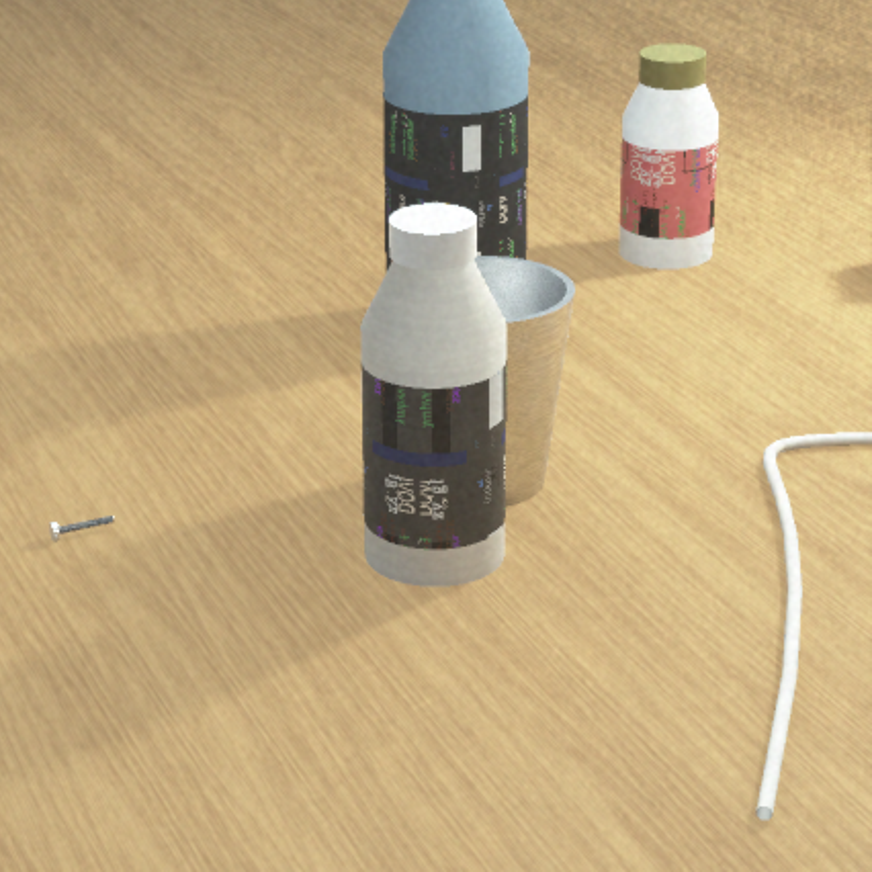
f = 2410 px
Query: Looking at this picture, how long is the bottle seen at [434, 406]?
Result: about 13.5 centimetres
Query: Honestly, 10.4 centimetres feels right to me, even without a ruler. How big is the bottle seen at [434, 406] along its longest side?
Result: about 13.5 centimetres
